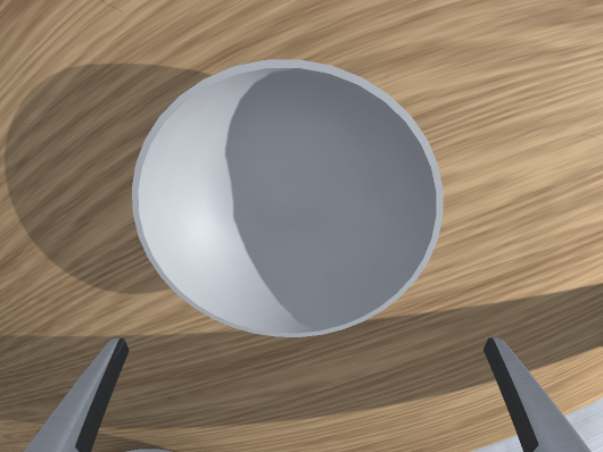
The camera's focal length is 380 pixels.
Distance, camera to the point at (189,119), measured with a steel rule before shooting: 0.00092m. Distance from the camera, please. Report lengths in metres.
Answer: About 0.151m, going by the photo. Is 0.00092m a typo?
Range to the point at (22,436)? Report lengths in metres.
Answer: approximately 0.383m
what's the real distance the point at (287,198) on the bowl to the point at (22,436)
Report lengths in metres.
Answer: approximately 0.532m
